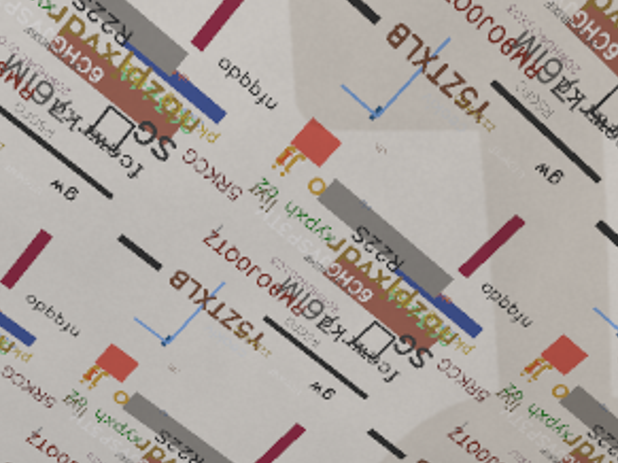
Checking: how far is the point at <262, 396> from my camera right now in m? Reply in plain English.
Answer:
The depth at the point at <262, 396> is 0.178 m.
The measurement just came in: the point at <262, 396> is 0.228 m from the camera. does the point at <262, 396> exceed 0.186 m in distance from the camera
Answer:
Yes.
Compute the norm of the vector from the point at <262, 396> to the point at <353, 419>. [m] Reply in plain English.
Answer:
Between the point at <262, 396> and the point at <353, 419>, the distance is 0.022 m.
